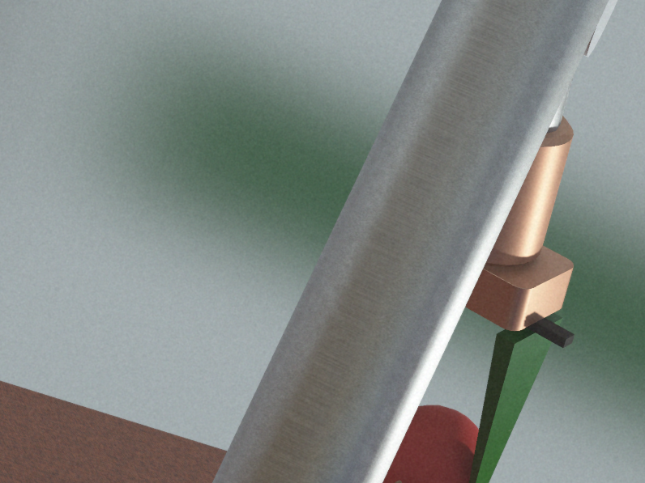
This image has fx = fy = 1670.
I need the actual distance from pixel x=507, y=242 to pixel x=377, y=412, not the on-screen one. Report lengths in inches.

That's roughly 15.3 in.

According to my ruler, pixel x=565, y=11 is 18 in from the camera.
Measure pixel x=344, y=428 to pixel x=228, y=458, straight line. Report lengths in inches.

I get 1.4 in.

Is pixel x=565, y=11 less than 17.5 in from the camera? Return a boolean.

False

